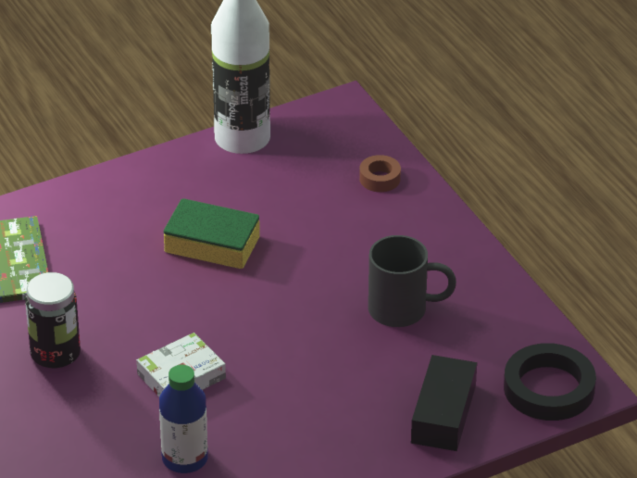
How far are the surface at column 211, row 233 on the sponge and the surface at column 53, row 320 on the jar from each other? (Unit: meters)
0.29
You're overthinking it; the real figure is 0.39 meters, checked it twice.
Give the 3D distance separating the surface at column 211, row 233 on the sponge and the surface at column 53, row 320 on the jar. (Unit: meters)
0.39
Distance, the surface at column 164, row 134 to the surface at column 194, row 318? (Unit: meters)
1.92
